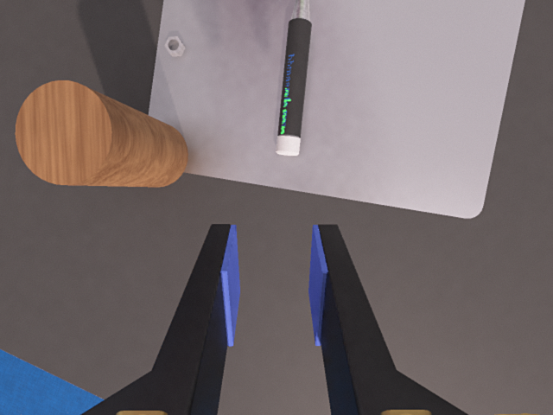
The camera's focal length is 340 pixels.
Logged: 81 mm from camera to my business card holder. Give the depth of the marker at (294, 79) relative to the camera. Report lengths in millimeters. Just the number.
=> 184
